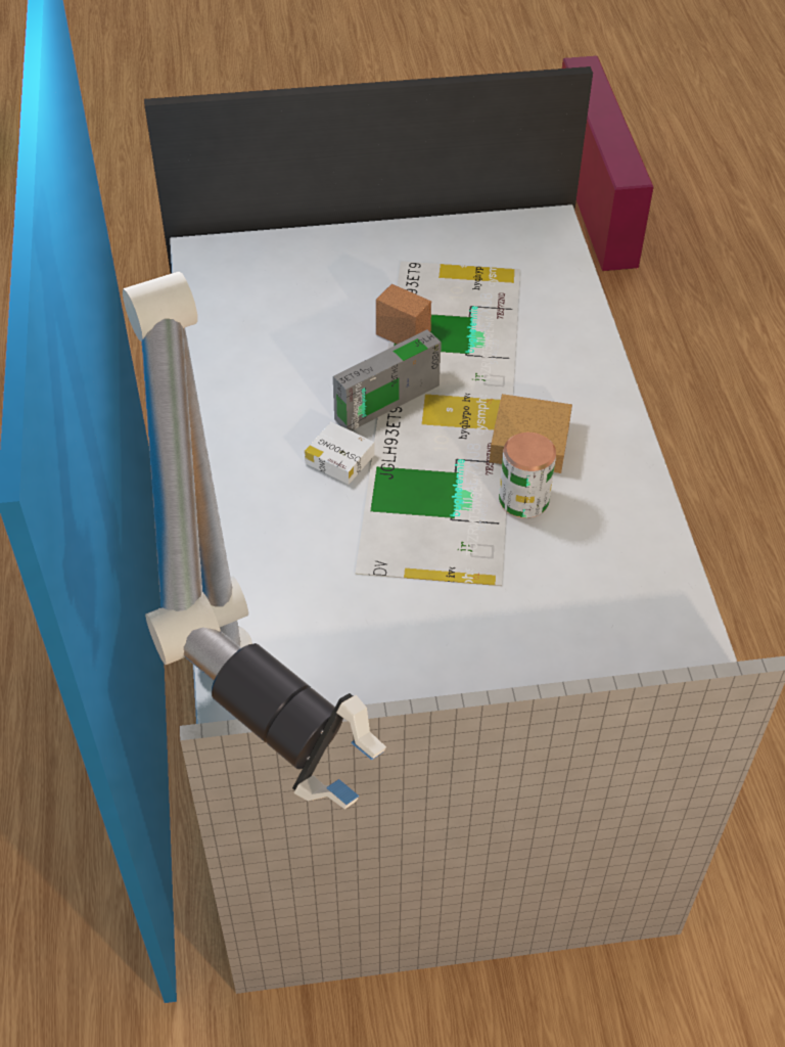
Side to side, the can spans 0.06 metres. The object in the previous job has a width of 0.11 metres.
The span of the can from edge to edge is 0.06 metres.
